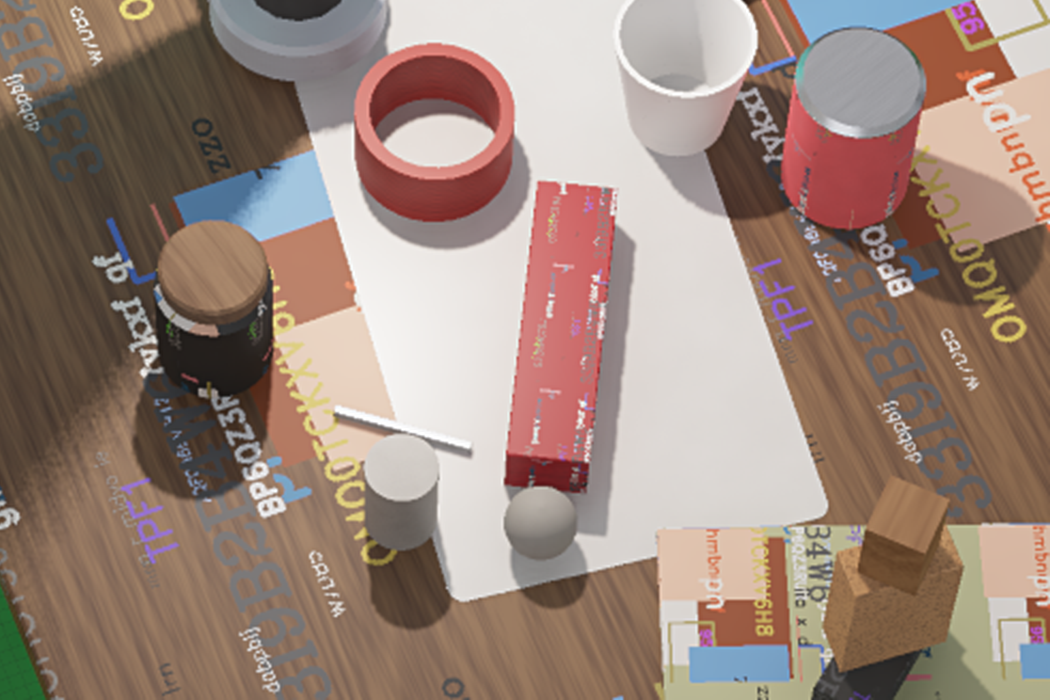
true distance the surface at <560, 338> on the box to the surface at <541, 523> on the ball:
0.12 metres.
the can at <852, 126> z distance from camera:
2.8 metres.
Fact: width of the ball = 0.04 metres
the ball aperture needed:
0.04 metres.
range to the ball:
2.75 metres.
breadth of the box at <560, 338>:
0.05 metres.
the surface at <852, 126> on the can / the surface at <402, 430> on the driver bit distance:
0.3 metres.
